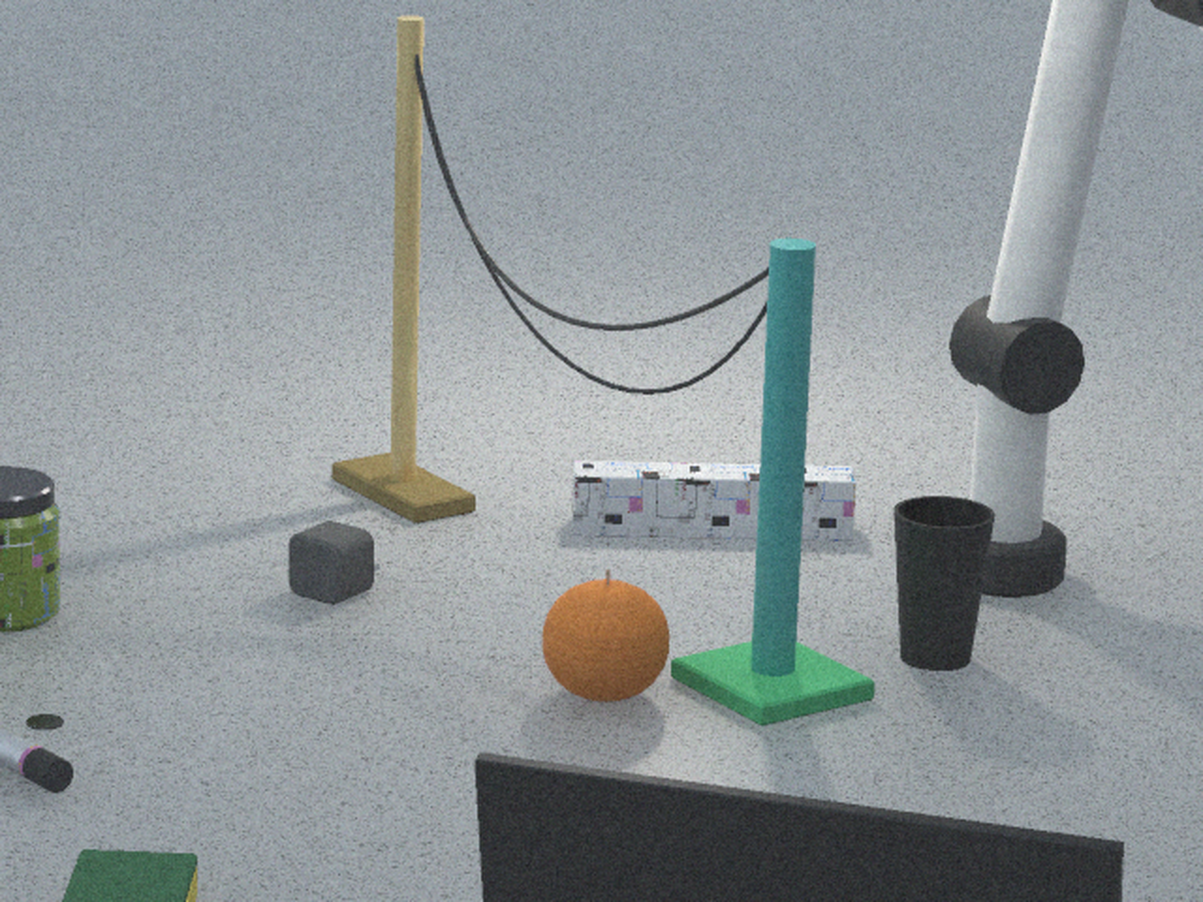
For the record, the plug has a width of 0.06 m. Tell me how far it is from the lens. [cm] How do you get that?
Physical size = 6.0 cm (your figure)
Edges: (288, 562), (374, 562)
Apparent size = 374 − 288 = 86 px
Focal length ≈ 3990 px
Depth = focal length × physical size / apparent size = 3990 × 6.0 / 86 = 278.4 cm
